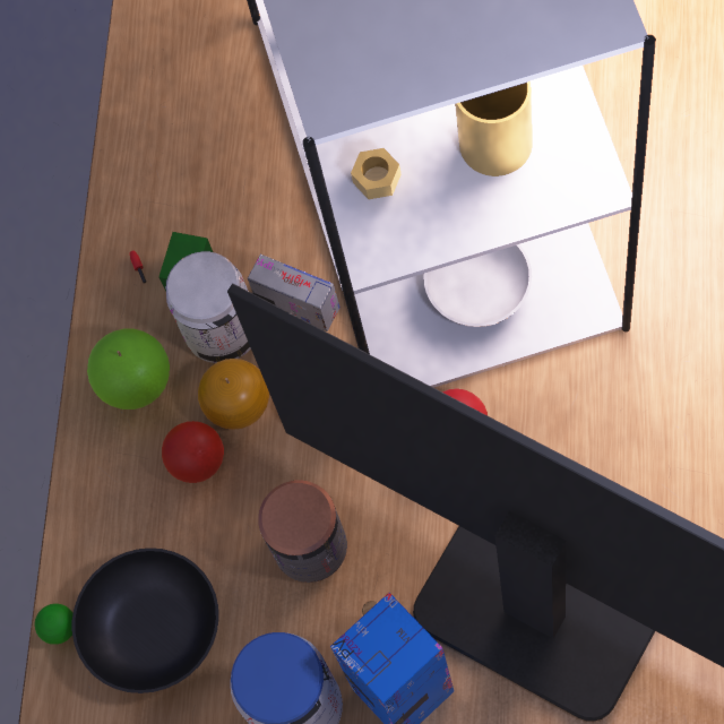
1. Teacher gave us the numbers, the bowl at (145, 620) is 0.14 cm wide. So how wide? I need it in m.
About 0.14 m, going by the photo. Is 0.14 cm a typo?
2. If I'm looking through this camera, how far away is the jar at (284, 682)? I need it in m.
approx. 1.7 m
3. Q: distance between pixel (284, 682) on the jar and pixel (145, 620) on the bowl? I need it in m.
approx. 0.23 m
